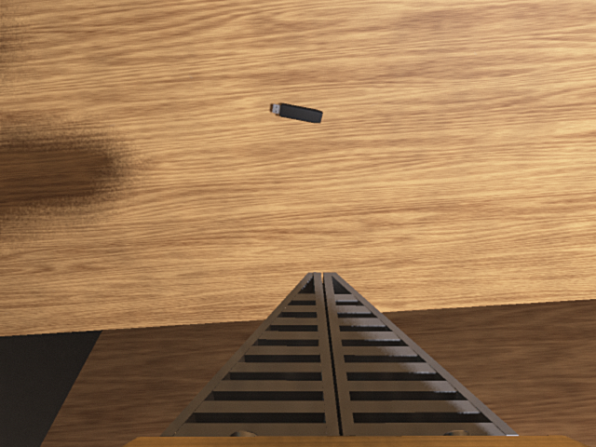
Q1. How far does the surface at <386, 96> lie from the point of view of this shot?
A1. The z-distance from the camera to the surface at <386, 96> is 12 inches.

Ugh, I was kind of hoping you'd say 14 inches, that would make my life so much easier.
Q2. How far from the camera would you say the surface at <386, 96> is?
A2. The camera depth at the surface at <386, 96> is 12 inches.

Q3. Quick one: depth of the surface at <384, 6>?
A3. The z-distance from the camera to the surface at <384, 6> is 10.4 inches.

